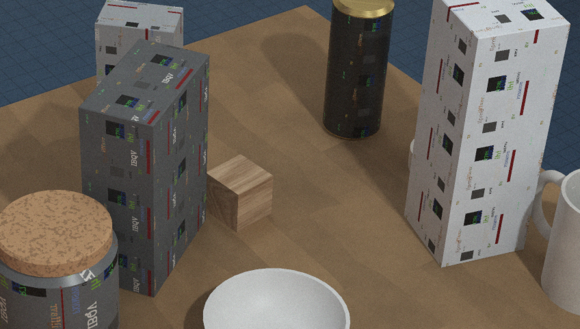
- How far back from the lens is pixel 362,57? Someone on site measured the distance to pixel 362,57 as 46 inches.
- 46 inches
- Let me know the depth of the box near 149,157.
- roughly 37.8 inches
